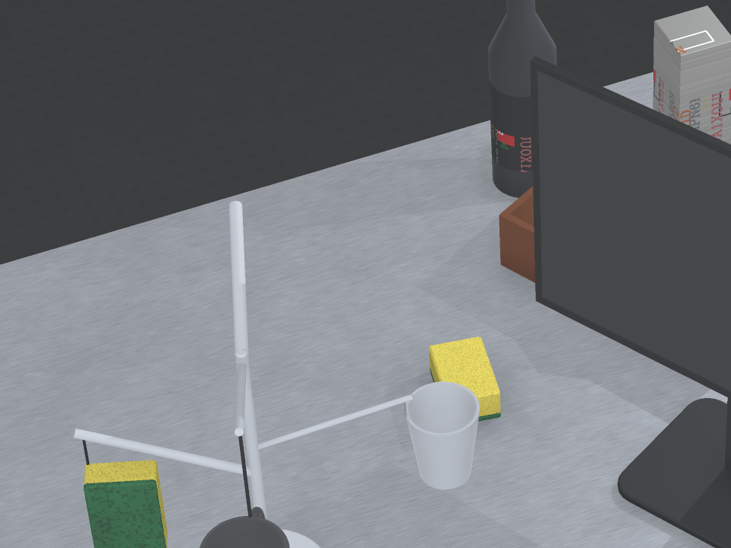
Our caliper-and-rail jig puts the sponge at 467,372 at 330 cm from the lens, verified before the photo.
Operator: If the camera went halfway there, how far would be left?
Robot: 165 cm
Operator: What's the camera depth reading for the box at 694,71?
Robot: About 348 cm
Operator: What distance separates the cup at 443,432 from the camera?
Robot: About 304 cm
